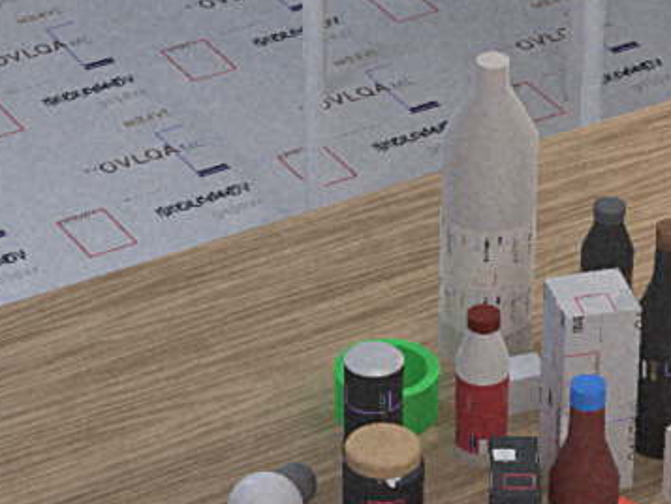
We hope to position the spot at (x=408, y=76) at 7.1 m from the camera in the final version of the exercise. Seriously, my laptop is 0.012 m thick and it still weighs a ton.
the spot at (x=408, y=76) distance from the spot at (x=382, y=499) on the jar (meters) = 2.5
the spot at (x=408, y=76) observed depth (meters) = 5.7
